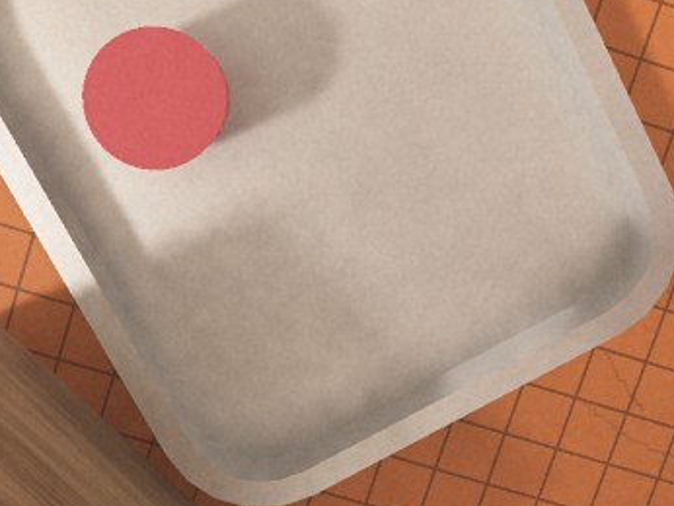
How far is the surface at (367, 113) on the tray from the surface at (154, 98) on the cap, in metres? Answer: 0.043 m
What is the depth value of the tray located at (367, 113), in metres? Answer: 0.15 m
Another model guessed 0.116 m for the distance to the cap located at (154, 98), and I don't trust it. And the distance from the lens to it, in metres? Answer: 0.122 m
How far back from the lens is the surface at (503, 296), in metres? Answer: 0.159 m
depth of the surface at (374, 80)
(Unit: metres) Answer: 0.149 m
